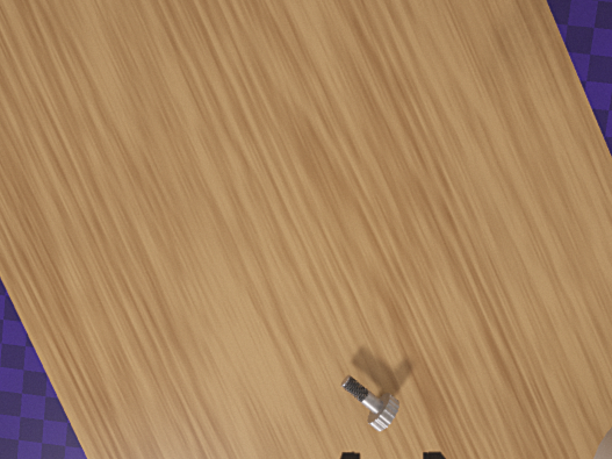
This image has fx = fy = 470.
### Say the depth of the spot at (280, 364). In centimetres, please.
19.7 centimeters

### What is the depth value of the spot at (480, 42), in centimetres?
18 centimeters

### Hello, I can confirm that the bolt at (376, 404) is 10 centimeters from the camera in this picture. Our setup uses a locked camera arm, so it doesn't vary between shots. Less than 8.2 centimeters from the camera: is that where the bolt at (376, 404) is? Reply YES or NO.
NO

